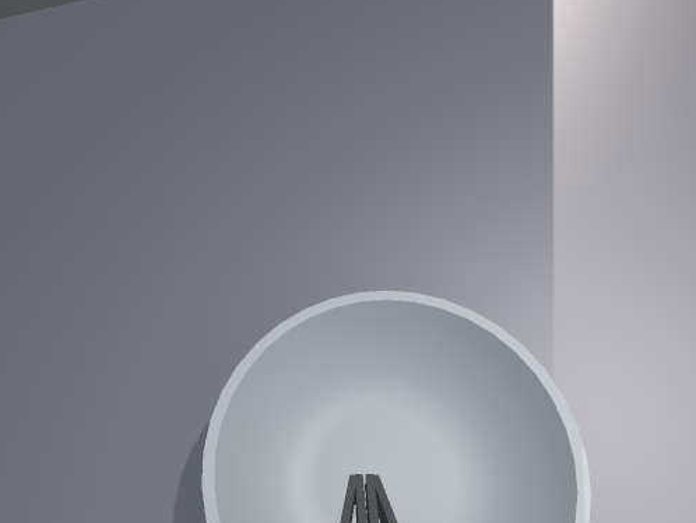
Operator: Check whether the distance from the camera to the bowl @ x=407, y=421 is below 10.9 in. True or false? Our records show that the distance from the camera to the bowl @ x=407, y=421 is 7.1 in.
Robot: True.
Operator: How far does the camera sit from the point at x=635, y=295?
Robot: 8.2 in.
